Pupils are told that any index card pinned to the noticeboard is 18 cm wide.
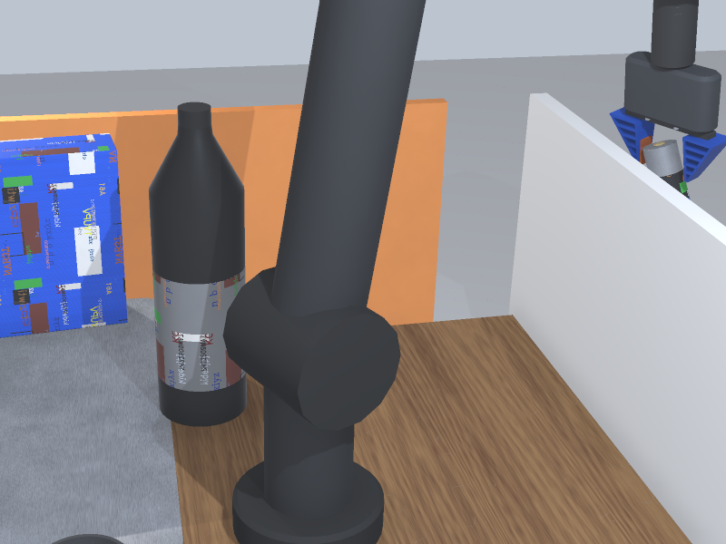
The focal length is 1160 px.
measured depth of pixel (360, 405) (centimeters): 91
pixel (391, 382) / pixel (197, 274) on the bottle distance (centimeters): 24
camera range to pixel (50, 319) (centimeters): 129
